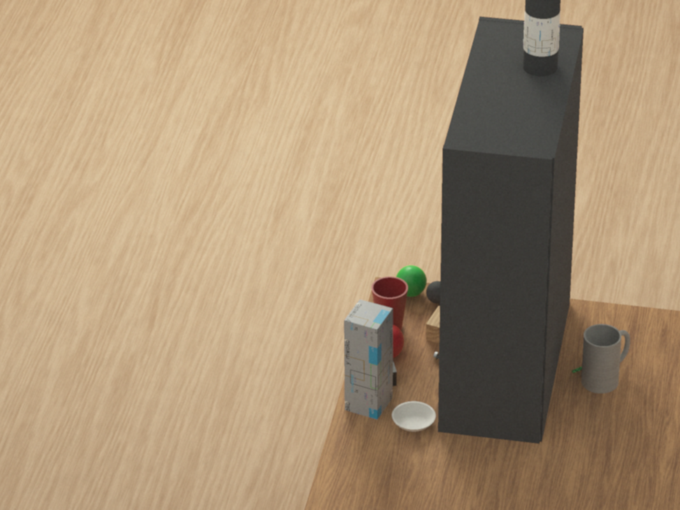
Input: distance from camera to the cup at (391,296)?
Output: Roughly 17.4 ft from the viewpoint.
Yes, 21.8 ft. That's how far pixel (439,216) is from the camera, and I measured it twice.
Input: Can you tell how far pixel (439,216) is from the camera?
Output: The depth is 21.8 ft.
